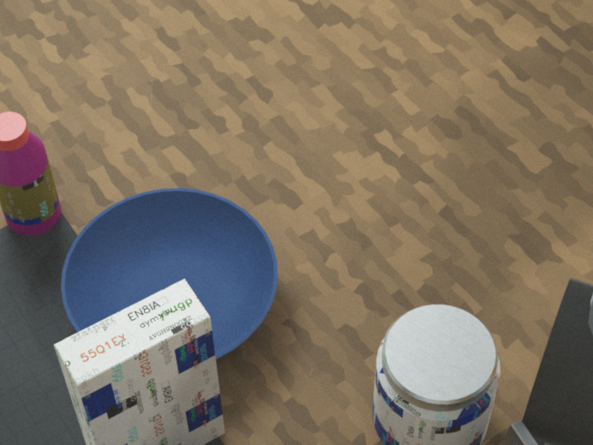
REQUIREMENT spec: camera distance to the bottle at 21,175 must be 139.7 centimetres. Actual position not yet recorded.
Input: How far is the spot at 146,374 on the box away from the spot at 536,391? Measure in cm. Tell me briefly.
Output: Estimated: 26 cm.
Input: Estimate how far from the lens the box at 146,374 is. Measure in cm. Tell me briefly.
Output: Maybe 86.4 cm.
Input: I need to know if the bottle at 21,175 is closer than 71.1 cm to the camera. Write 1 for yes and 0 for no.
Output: 0
